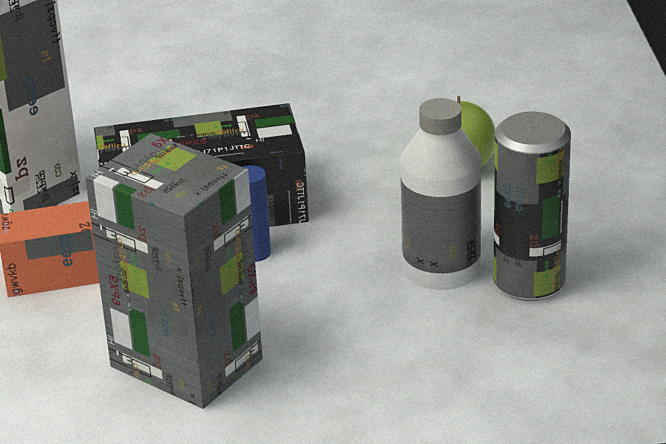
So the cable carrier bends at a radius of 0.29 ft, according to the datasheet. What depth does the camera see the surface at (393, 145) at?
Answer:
The distance between the lens and the surface at (393, 145) is 5.1 ft.
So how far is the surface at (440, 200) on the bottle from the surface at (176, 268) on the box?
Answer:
The straight-line distance between the surface at (440, 200) on the bottle and the surface at (176, 268) on the box is 0.7 ft.
